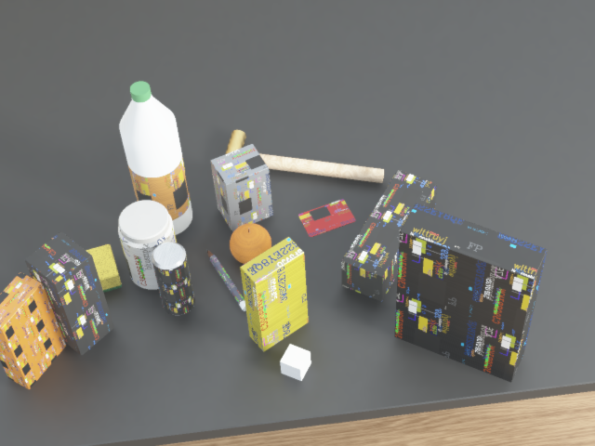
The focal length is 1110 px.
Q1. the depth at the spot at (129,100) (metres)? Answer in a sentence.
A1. The depth is 2.11 m.

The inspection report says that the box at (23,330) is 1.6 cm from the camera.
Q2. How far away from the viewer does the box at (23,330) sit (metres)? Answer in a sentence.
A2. 1.6 cm can't be right. It looks like about 1.64 m.

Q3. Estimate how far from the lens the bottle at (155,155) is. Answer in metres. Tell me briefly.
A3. 1.74 m, roughly.

